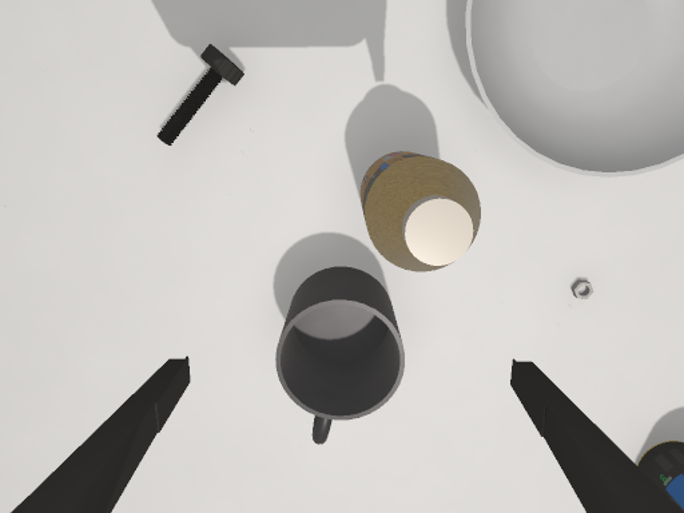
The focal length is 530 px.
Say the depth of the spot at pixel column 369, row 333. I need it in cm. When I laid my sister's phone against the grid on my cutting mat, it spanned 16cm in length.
40.5cm
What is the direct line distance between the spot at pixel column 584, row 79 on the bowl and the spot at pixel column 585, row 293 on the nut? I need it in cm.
15.4cm
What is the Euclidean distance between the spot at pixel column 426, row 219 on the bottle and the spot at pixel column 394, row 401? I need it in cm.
23.3cm
